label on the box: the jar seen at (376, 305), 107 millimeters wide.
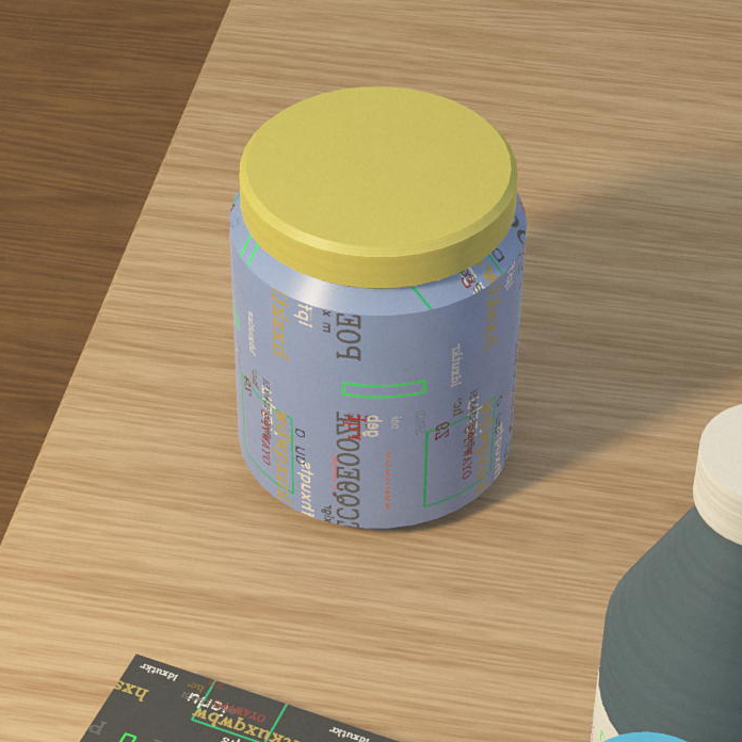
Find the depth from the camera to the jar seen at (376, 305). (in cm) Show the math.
True size ≈ 10.7 cm (from the question)
Opposite edges: (232, 307), (520, 307)
Apparent size = 520 − 232 = 288 px
Focal length ≈ 2270 px
Distance from the camera = focal length × true size ÷ apparent size = 2270 × 10.7 ÷ 288 = 84.3 cm
